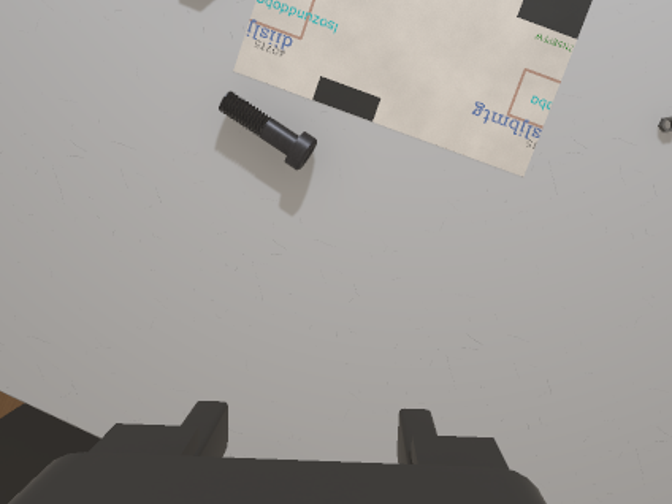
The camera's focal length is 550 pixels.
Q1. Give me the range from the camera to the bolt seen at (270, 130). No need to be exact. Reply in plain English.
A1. It's roughly 36cm from the lens.

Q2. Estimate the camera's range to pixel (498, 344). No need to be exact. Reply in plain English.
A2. Close to 38cm.

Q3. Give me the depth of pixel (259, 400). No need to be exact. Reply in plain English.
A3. I'd say 40cm.

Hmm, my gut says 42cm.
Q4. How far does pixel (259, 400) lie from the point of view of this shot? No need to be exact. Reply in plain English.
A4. It's 40cm away.

